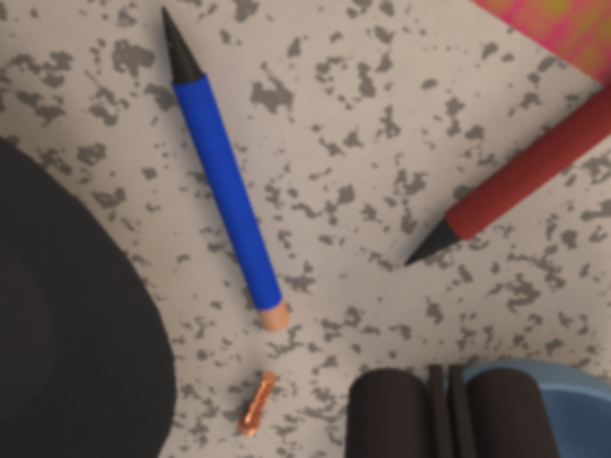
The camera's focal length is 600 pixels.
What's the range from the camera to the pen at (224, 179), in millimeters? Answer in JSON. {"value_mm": 191}
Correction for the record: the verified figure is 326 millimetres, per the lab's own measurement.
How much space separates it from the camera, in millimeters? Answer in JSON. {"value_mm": 326}
